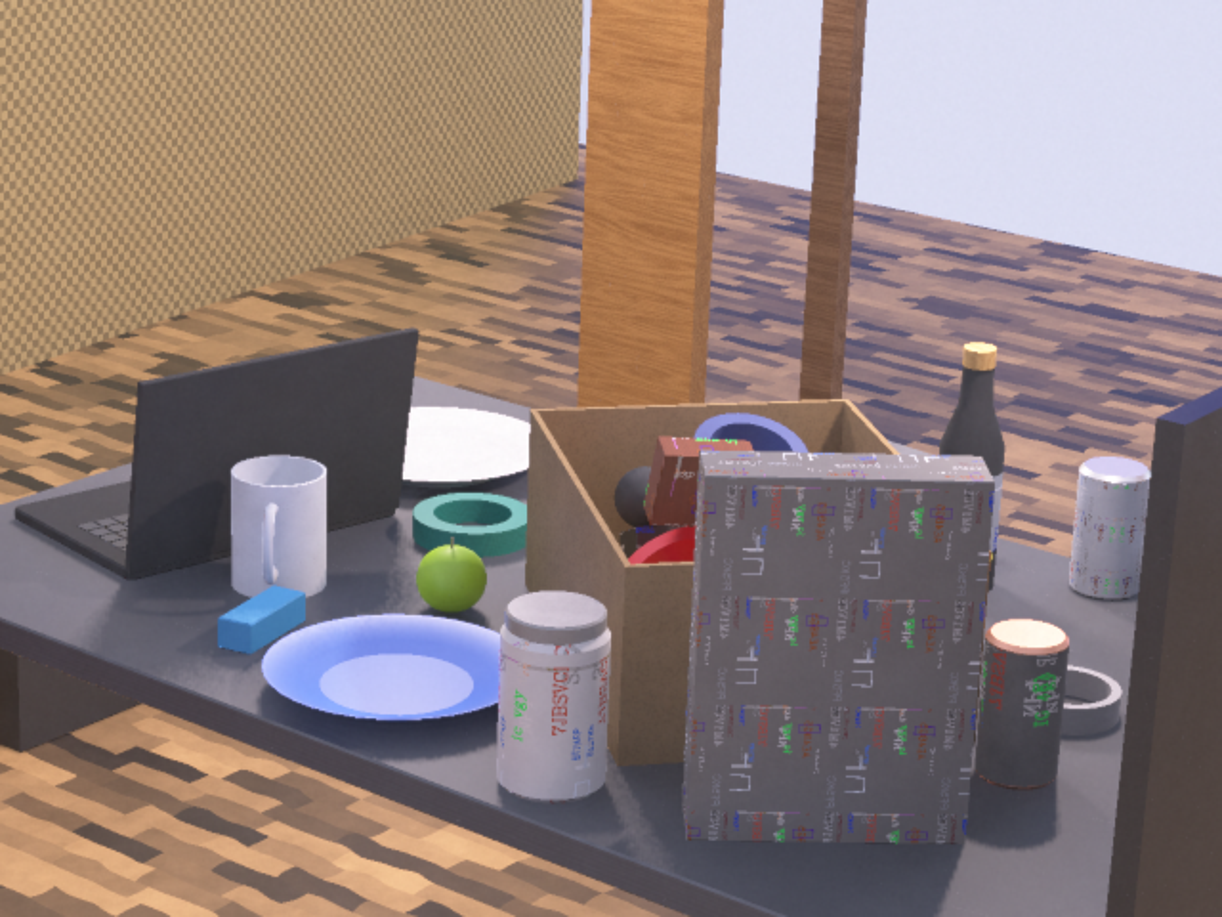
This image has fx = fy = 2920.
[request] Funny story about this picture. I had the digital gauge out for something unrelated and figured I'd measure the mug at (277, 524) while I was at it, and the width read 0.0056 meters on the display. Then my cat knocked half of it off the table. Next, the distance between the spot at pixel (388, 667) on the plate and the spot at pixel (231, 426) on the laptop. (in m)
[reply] ~0.32 meters.
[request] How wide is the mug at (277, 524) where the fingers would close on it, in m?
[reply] I think there's been a mix-up: it looks like 0.08 meters, not 0.0056 meters.
